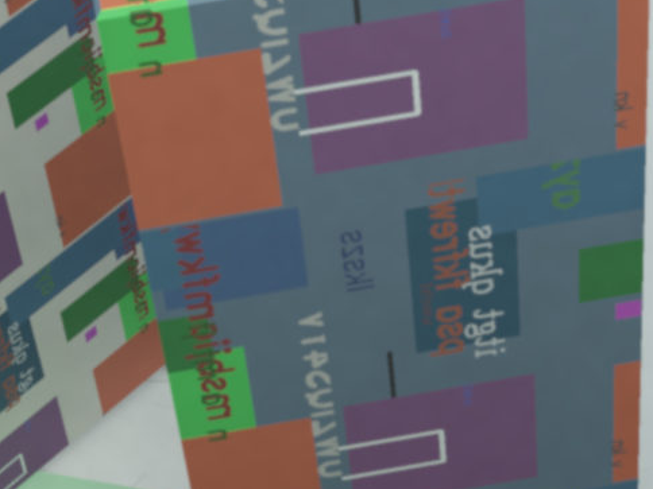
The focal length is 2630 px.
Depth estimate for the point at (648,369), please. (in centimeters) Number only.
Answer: 51.3
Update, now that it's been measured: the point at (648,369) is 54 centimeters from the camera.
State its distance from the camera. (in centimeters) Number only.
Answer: 54
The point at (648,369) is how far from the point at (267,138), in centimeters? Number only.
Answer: 21
